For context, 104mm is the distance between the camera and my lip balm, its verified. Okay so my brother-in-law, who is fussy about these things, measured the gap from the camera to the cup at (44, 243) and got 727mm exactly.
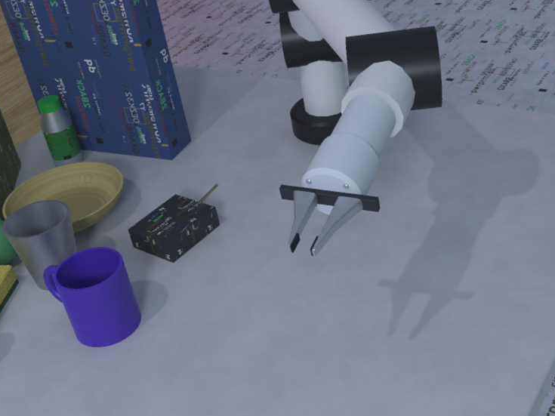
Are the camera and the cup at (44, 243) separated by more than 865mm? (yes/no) No
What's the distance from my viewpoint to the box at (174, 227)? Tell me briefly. Relative to the camera, the box at (174, 227) sits at a depth of 776mm.
